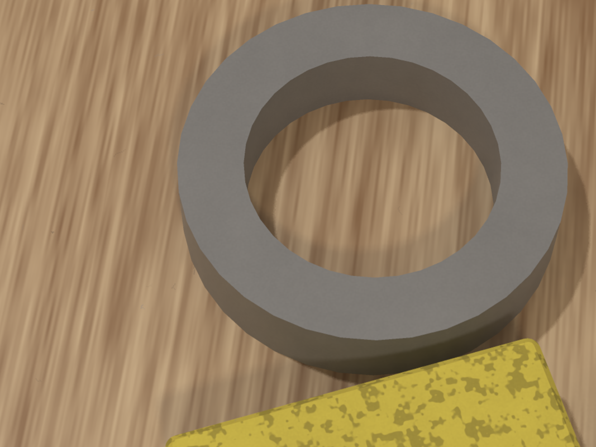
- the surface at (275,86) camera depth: 52 centimeters
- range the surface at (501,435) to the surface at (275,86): 13.1 centimeters
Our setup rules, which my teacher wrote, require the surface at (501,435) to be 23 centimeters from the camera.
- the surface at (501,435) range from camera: 45.9 centimeters
